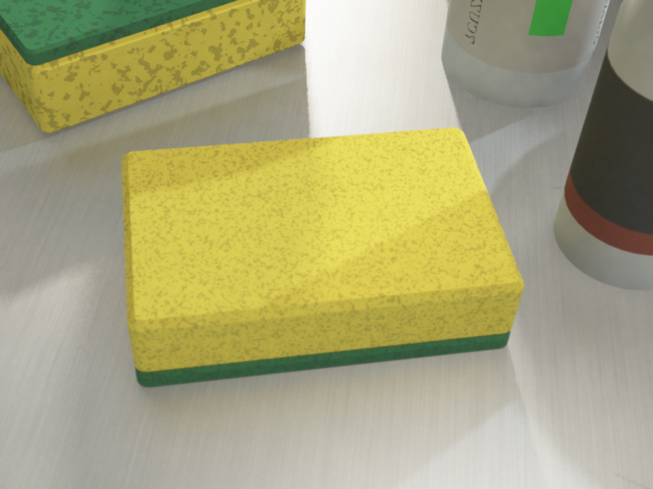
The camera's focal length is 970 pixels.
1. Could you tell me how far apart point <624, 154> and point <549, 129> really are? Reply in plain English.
It comes to 3.1 inches.
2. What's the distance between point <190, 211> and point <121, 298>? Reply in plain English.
Roughly 1.3 inches.
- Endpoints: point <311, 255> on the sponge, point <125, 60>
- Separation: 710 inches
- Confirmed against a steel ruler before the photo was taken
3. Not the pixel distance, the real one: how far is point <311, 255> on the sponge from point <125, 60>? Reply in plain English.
About 4.2 inches, going by the photo. Is 710 inches a typo?
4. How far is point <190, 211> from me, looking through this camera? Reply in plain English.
Approximately 10.2 inches.
